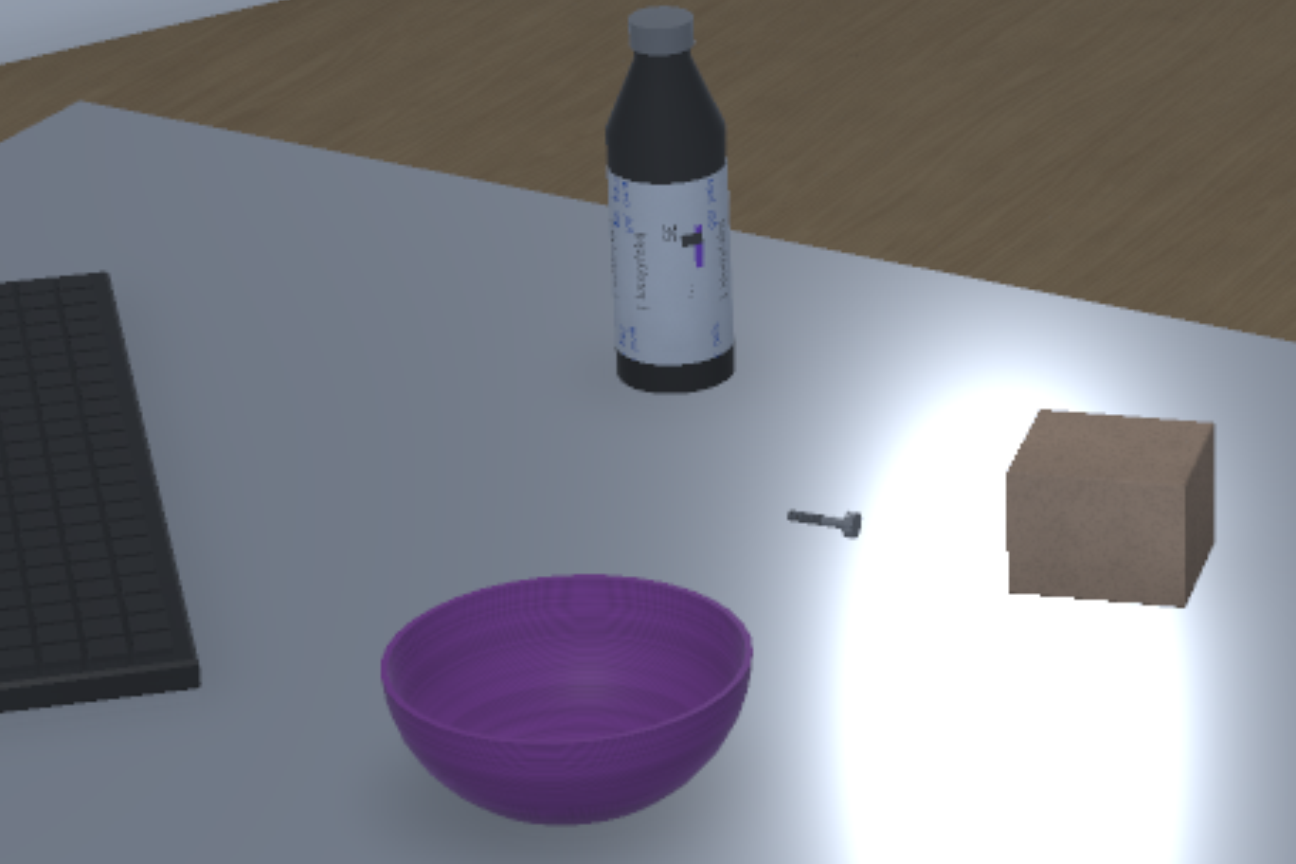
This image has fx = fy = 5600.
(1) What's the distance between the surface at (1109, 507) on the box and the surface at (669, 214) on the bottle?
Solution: 1 foot.
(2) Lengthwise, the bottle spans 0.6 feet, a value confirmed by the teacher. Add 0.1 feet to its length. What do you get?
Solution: 0.7 feet.
